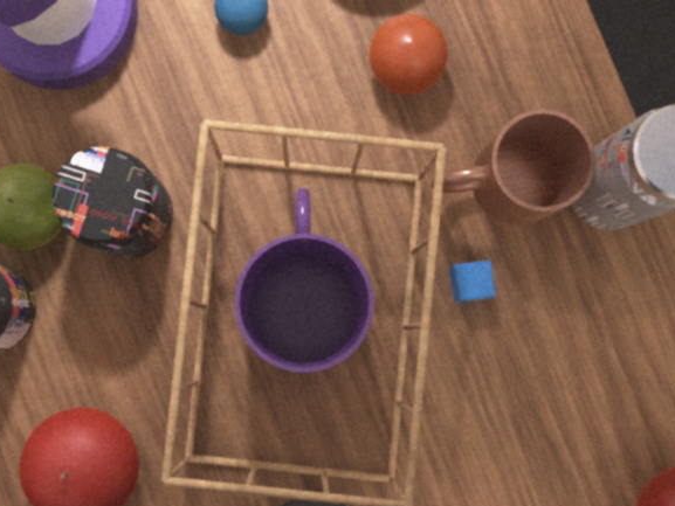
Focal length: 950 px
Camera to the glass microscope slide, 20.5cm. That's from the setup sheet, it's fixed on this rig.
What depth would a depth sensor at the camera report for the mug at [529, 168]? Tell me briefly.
Maybe 70.1cm.
